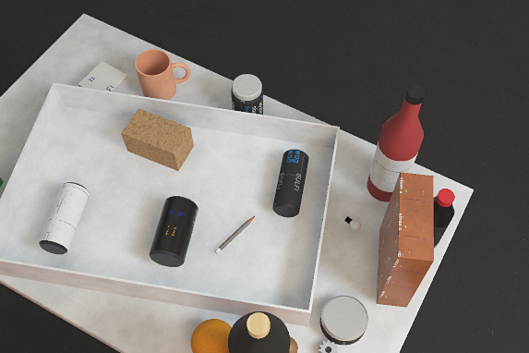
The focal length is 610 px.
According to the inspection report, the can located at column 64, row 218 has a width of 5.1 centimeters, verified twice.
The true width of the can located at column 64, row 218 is 5.1 centimeters.
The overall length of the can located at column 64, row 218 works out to 13.9 centimeters.
